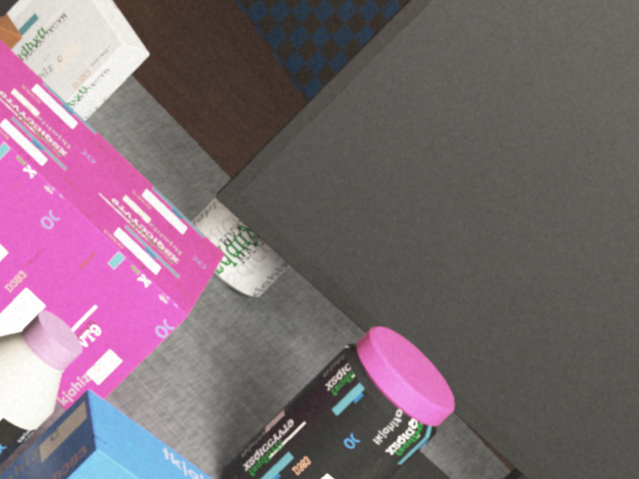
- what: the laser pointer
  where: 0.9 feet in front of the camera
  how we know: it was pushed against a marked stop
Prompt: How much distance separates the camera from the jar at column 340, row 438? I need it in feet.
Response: 8.2 feet

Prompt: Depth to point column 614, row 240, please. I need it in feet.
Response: 8.8 feet

